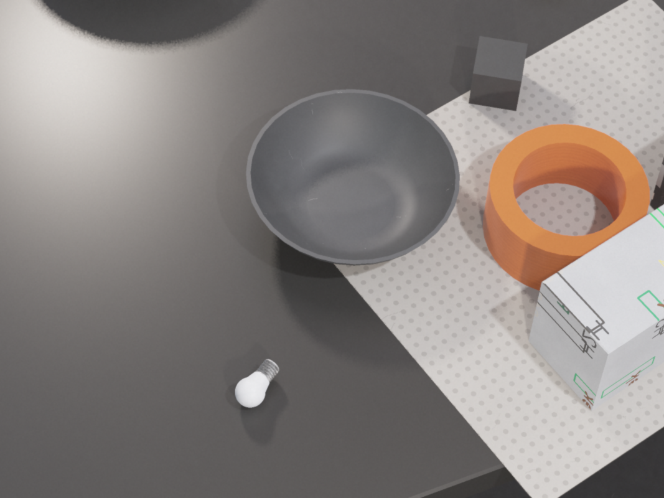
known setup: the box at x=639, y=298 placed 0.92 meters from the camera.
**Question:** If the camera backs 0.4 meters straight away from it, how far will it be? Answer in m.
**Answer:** 1.32 meters.

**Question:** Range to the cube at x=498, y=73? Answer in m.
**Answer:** 1.03 meters.

